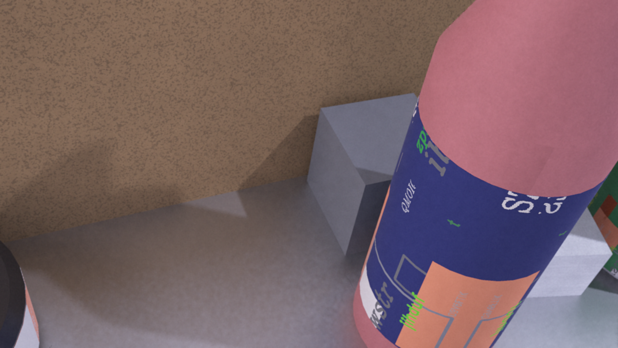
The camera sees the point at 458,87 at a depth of 17 cm.
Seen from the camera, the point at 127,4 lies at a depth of 21 cm.
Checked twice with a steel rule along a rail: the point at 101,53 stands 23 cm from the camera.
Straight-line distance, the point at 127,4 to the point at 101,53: 2 cm.
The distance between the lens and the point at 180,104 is 26 cm.
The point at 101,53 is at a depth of 23 cm.
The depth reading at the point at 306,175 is 33 cm.
